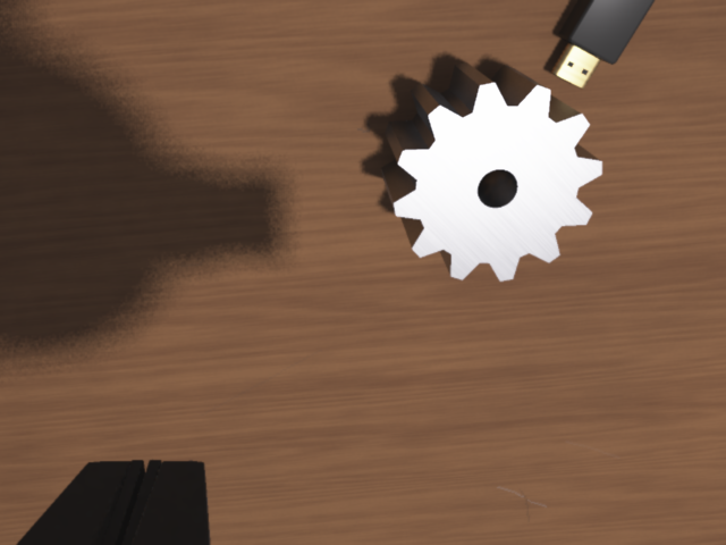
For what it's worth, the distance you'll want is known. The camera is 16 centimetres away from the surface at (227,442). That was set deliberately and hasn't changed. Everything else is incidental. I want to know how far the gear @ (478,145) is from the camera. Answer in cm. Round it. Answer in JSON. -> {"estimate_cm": 11}
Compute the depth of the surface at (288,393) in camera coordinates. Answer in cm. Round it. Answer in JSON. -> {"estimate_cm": 16}
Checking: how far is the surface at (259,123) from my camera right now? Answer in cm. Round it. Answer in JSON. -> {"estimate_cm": 13}
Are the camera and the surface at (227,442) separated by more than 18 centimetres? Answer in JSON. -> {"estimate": false}
